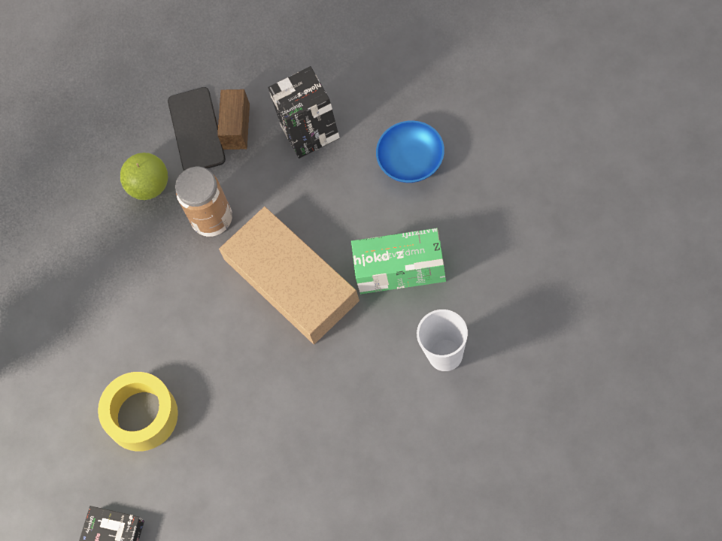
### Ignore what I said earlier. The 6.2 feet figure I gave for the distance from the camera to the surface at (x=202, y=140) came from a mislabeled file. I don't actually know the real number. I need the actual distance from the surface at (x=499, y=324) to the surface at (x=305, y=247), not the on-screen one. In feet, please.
Looks like 1 foot.

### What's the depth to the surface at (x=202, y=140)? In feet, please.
Approximately 7.8 feet.

